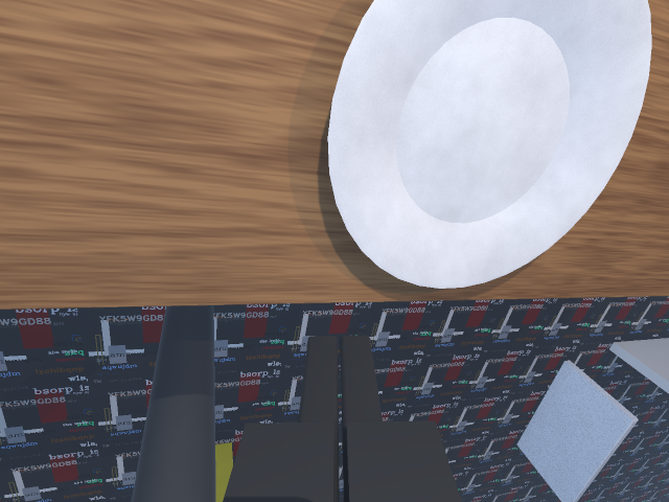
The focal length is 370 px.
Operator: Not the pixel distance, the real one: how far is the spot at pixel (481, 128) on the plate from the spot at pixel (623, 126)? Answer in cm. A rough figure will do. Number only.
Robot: 11
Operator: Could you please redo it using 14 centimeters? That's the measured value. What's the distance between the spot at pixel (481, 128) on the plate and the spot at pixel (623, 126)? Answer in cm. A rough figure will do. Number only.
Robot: 14
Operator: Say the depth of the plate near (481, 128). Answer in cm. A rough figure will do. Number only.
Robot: 31
